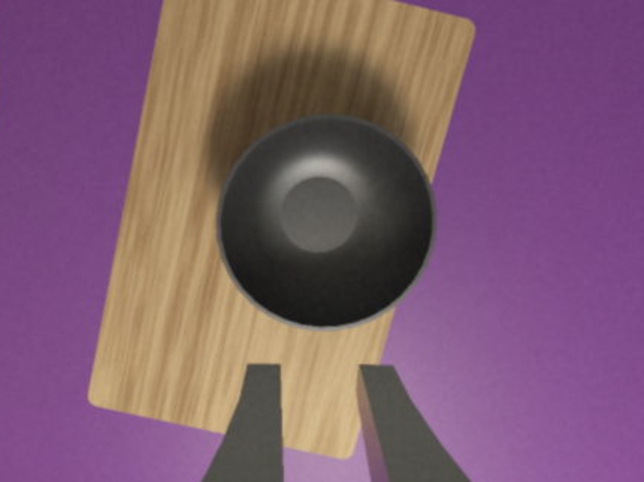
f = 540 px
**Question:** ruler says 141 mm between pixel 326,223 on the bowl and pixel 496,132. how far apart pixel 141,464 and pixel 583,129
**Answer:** 431 mm

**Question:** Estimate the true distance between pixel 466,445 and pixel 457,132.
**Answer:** 253 mm

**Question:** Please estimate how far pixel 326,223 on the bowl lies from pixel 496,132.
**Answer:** 141 mm

